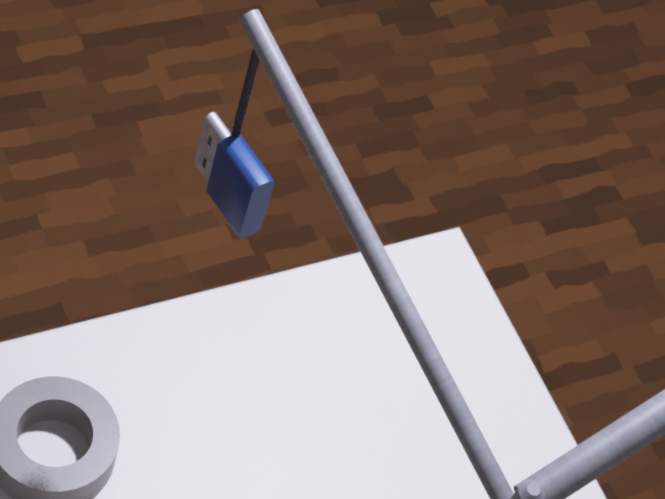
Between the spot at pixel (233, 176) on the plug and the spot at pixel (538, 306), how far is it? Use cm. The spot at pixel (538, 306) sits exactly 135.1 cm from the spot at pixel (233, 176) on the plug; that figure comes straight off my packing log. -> 135.1
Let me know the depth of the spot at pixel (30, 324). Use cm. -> 170.7
